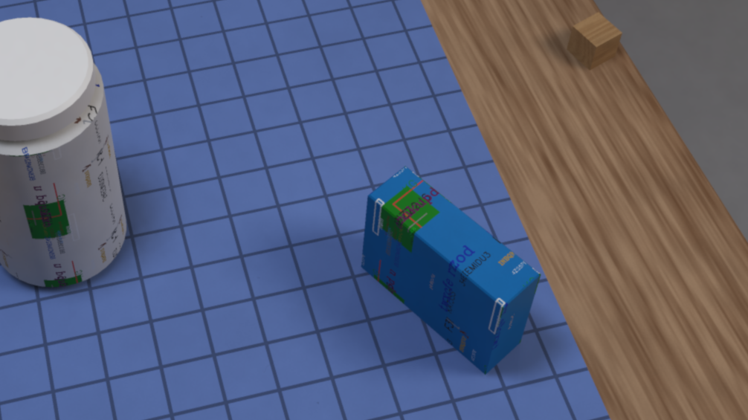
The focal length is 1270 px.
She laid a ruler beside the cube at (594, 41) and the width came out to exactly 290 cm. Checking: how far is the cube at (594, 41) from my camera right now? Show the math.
290 cm can't be right, so I'll go by the picture.
Physical size: about 3.1 cm
Endpoints: (576, 24), (612, 57)
Size in pixels = sqrt((612 - 576)^2 + (57 - 24)^2) = 49 px
Depth = focal length * physical size / size in pixels = 1270 * 3.1 / 49 = 80.3 cm
